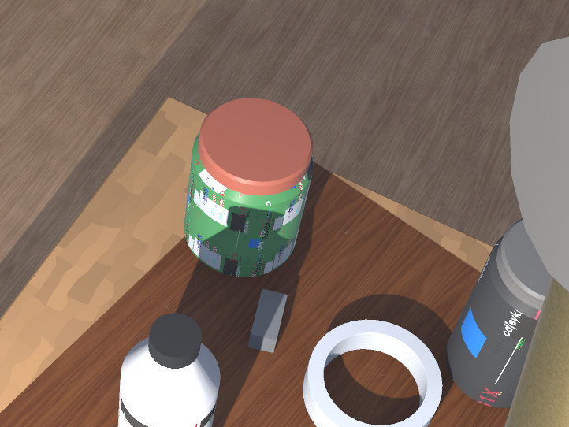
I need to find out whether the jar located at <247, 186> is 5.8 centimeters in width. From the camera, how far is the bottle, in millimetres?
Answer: 718 millimeters
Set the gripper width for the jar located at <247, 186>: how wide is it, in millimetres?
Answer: 83 millimeters
